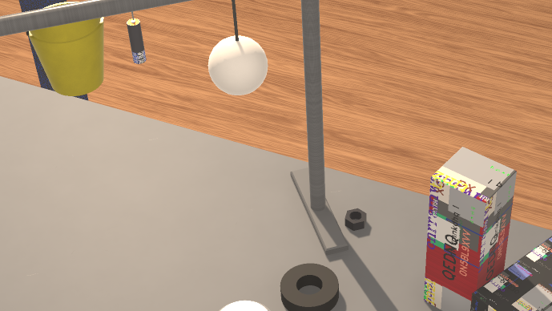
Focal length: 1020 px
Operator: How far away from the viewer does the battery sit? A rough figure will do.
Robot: 109 cm.
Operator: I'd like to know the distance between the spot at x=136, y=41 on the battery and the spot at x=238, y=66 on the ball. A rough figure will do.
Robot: 12 cm.
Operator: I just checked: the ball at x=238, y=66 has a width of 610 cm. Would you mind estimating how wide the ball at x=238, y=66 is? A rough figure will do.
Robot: That 610 cm doesn't fit this picture. I'd estimate 7 cm.
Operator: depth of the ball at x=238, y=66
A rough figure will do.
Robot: 113 cm.
